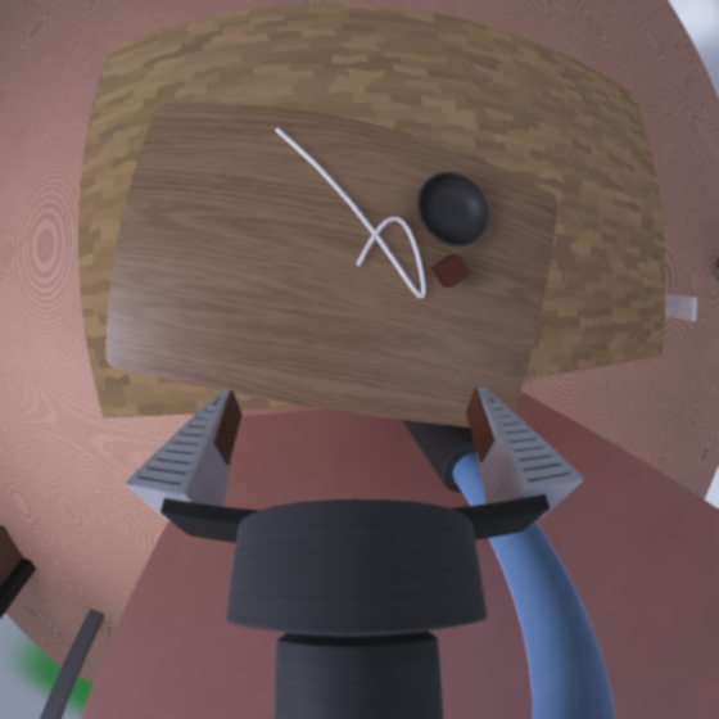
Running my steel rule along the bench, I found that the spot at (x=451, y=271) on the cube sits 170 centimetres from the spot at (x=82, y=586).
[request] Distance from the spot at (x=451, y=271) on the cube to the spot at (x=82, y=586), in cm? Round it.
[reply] 170 centimetres.
